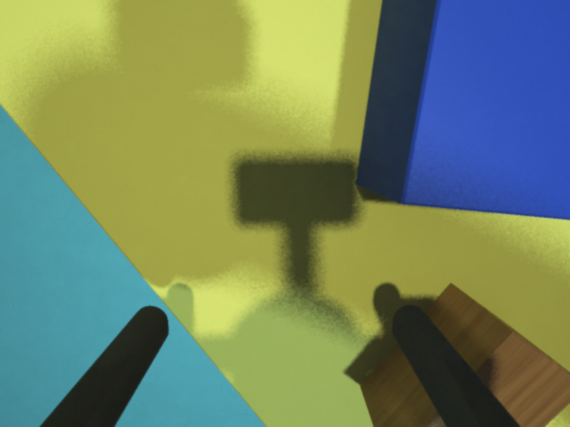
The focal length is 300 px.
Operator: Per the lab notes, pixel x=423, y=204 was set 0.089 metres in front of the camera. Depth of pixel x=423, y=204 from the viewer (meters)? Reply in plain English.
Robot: Relative to the camera, pixel x=423, y=204 sits at a depth of 0.089 metres.
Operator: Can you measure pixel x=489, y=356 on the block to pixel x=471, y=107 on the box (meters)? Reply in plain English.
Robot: The vector from pixel x=489, y=356 on the block to pixel x=471, y=107 on the box has a length of 0.093 metres.
